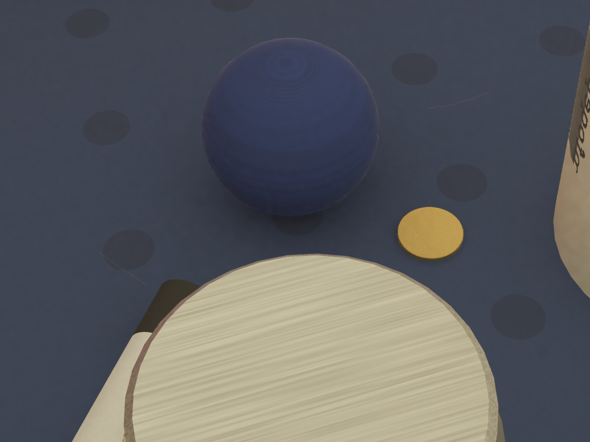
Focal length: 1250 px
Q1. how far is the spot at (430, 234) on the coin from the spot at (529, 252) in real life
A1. about 3cm

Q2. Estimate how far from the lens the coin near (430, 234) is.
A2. about 40cm

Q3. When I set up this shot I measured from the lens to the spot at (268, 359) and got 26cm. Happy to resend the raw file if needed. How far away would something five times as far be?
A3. 130cm

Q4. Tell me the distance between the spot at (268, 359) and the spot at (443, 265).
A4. about 16cm

